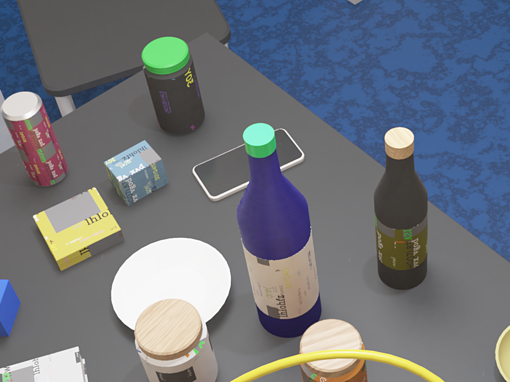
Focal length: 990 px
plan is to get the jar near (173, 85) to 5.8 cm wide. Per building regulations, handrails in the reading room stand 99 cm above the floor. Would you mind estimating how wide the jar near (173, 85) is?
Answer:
6.6 cm
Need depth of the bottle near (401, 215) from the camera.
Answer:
107.9 cm
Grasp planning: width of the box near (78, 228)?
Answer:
8.8 cm
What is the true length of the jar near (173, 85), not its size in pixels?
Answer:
13.7 cm
